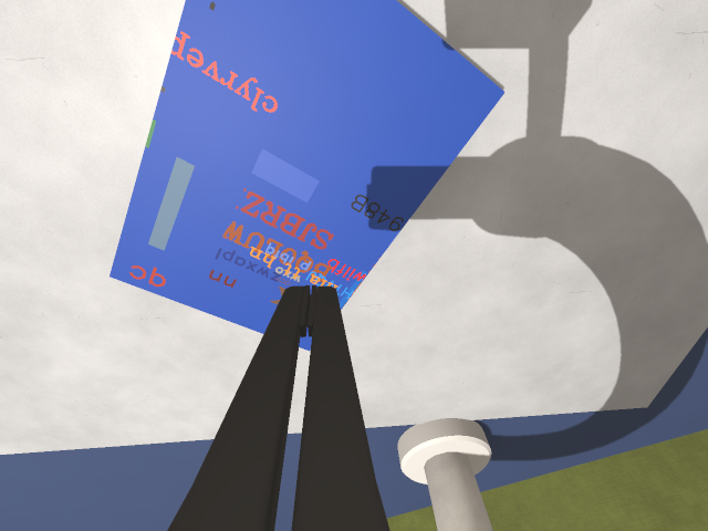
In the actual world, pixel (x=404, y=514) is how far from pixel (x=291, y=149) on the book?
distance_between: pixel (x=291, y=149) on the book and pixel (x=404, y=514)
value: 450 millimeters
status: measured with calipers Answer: It comes to 450 millimeters.
